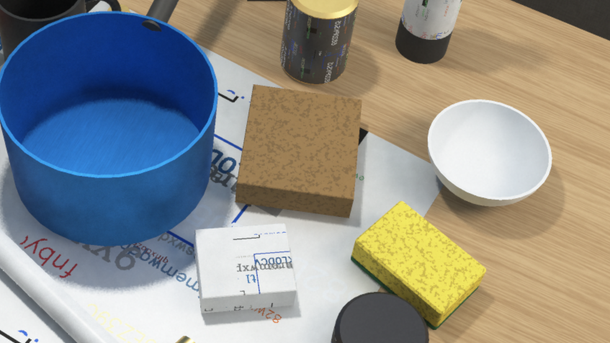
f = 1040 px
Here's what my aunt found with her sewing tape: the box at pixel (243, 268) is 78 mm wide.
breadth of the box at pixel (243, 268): 78 mm
